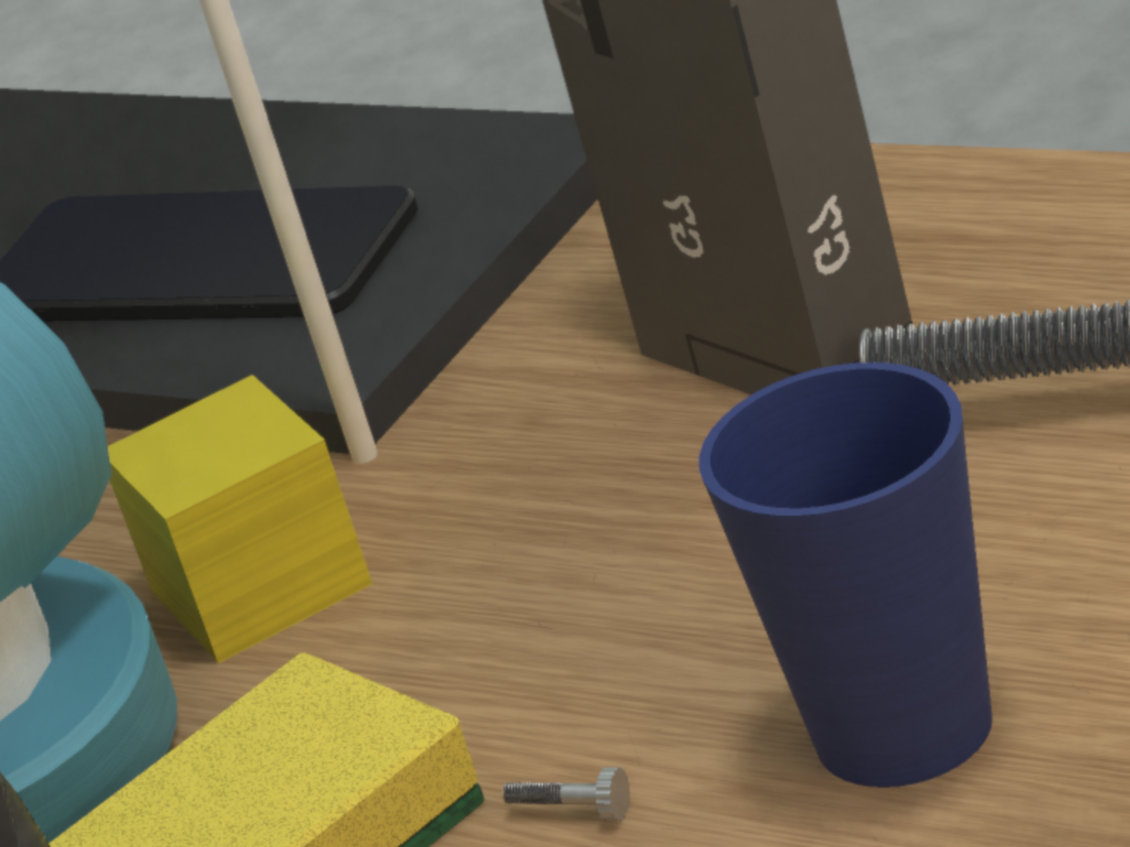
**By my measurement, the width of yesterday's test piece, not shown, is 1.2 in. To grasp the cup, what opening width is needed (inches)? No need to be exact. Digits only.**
2

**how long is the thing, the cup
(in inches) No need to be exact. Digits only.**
4

